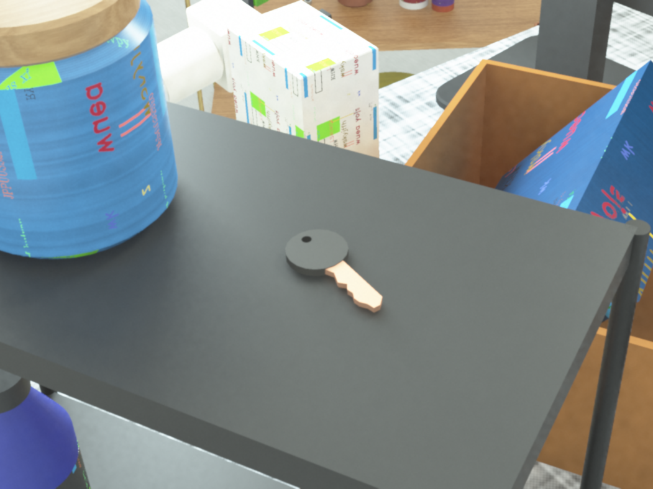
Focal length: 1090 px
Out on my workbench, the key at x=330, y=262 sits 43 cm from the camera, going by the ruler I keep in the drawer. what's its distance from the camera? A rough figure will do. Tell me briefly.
The stated value is 43 cm.

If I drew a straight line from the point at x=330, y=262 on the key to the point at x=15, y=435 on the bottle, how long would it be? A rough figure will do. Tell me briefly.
I get 22 cm.

